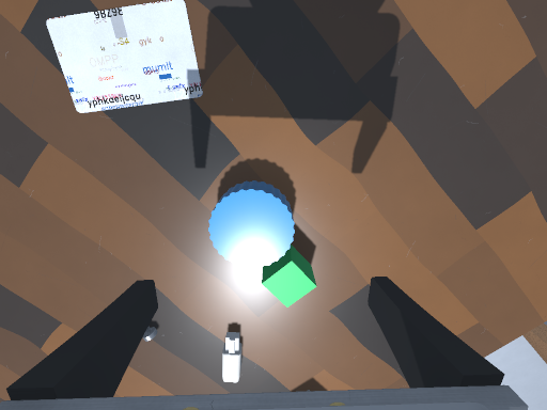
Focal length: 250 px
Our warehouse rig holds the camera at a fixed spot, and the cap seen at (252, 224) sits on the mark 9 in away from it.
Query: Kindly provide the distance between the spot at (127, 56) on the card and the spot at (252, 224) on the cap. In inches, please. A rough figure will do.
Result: Roughly 7 in.
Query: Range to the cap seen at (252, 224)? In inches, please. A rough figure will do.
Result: 9 in.
